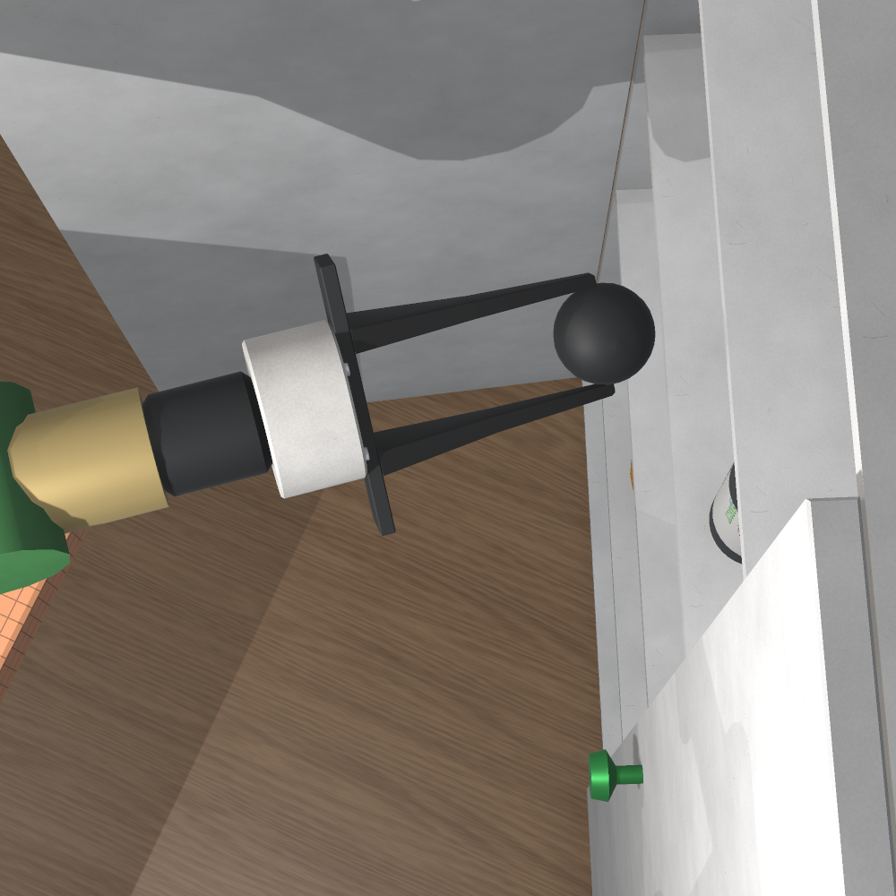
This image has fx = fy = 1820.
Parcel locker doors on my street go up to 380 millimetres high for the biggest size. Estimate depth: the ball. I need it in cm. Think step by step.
Real size: about 3.9 cm
Opposite edges: (553, 333), (655, 333)
Apparent size = 655 - 553 = 102 px
Distance from the camera = focal length * real size / apparent size = 1820 * 3.9 / 102 = 69.6 cm
